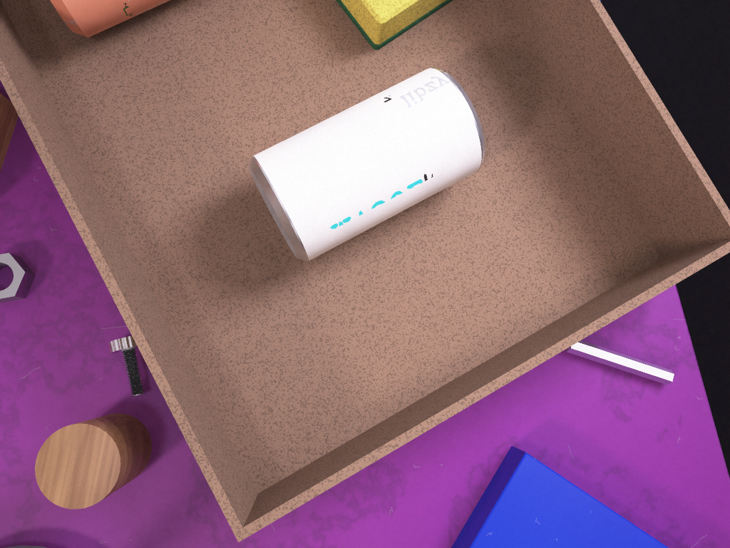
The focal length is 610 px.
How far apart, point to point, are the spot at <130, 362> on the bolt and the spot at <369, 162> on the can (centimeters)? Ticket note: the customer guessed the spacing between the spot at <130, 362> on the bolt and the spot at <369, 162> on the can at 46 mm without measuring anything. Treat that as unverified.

approximately 17.8cm

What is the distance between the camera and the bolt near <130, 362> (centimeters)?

approximately 35cm

